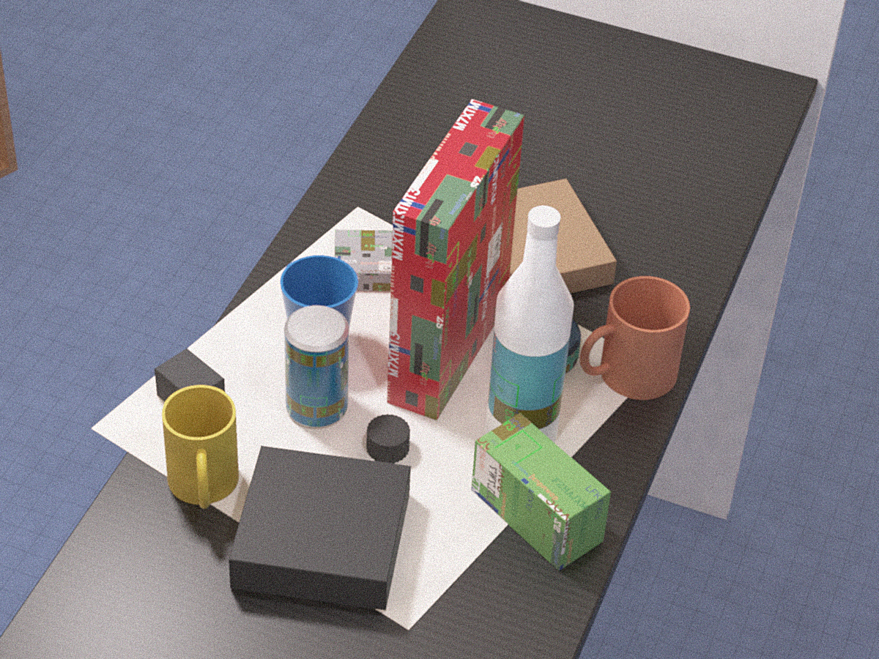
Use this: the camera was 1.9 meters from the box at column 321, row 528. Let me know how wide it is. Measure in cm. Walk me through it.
Depth = 190.0 cm, as given
Edge pixels: (241, 515), (400, 538)
Apparent size = sqrt((400 - 241)^2 + (538 - 515)^2) = 161 px
Focal length ≈ 1950 px
Real size = depth * apparent size / focal length = 190.0 * 161 / 1950 = 15.7 cm
